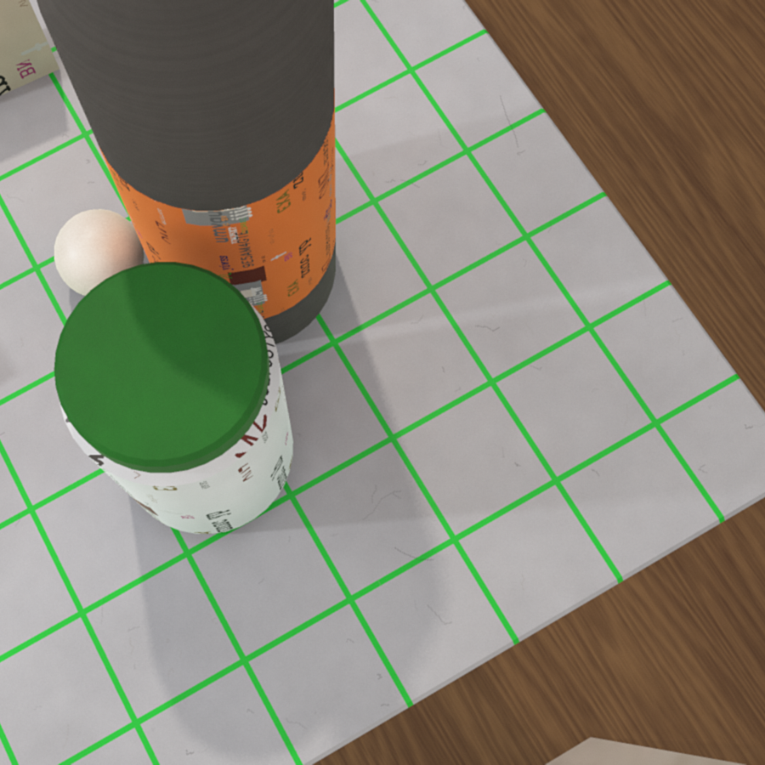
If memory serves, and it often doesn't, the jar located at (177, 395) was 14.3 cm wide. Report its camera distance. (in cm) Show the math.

Real size ≈ 7.8 cm
Edges: (108, 473), (259, 313)
Apparent size = √((259 − 108)² + (473 − 313)²) = 220 px
Focal length ≈ 1060 px
Depth = focal length × real size / apparent size = 1060 × 7.8 / 220 = 37.6 cm
